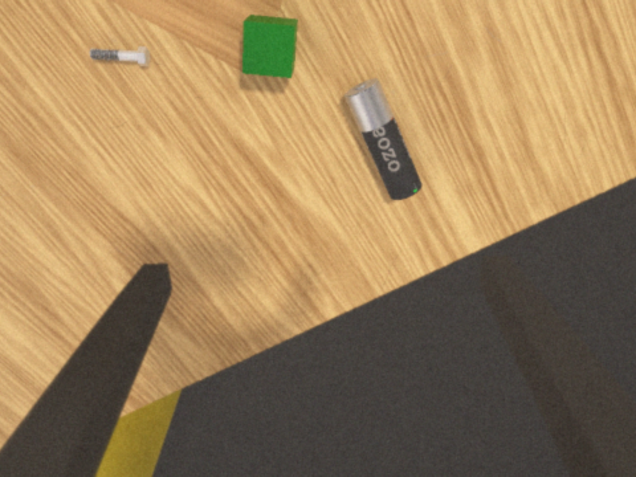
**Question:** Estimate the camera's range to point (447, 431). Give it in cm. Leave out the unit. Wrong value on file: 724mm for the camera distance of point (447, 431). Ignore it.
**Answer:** 135

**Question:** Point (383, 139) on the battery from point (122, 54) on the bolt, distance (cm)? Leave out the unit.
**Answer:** 15.3

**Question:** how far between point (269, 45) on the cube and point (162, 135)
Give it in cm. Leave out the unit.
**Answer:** 9.5

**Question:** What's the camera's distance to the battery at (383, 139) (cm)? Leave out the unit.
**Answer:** 29.9

